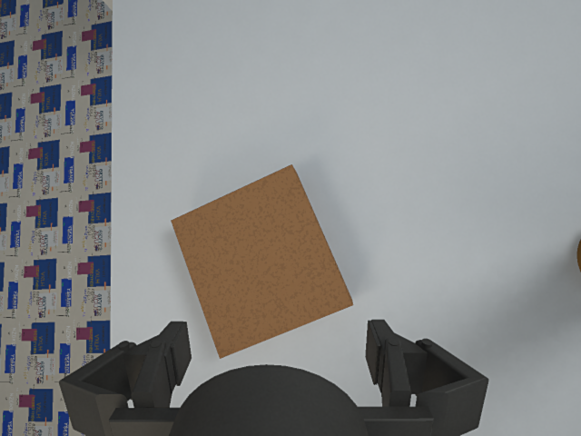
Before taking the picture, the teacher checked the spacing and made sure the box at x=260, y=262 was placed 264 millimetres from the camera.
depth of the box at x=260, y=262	264 millimetres
